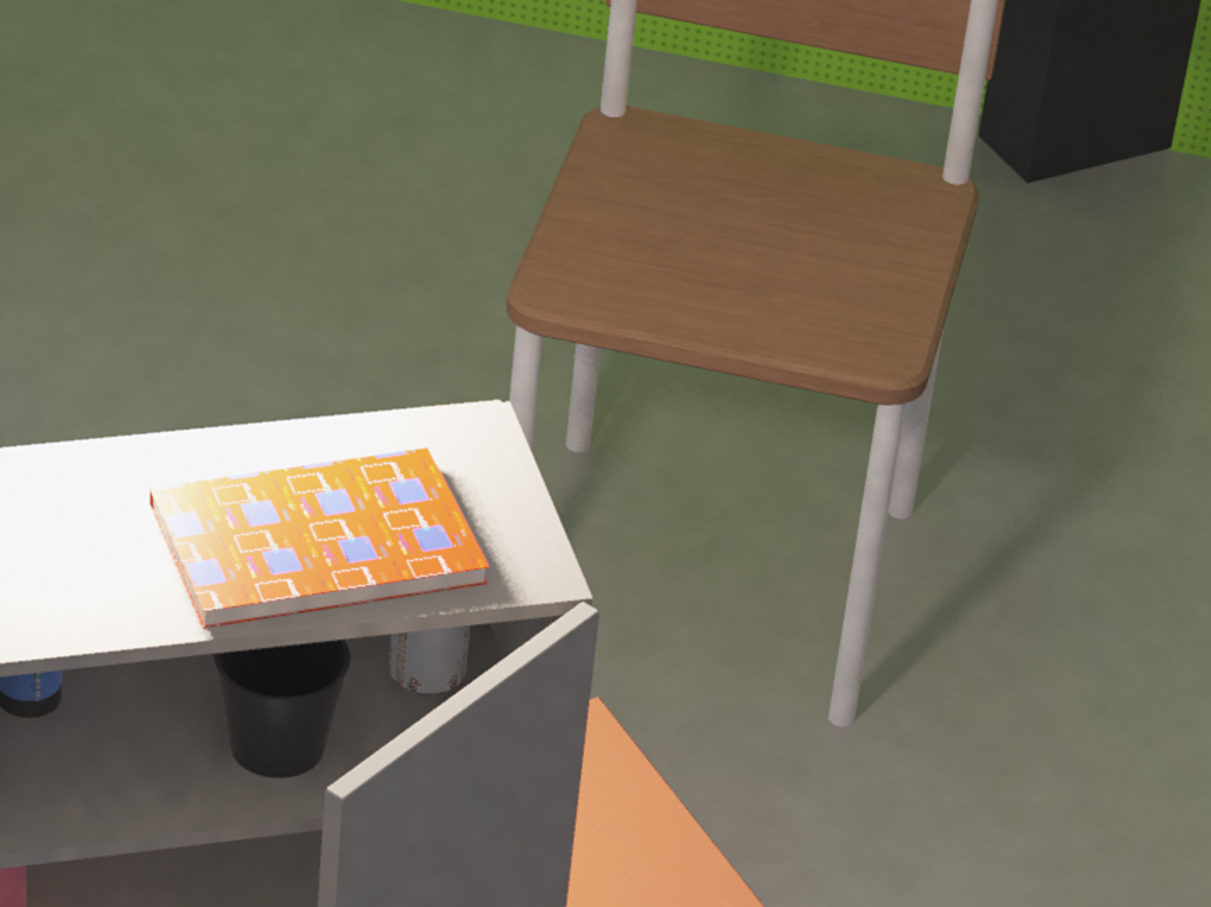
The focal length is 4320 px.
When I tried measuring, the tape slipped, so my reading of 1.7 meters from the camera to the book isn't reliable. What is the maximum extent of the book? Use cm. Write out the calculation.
Depth ≈ 279.8 cm
Edges: (173, 558), (460, 513)
Apparent size = sqrt((460 - 173)^2 + (558 - 513)^2) = 291 px
Physical size = depth * apparent size / focal length = 279.8 * 291 / 4320 = 18.8 cm
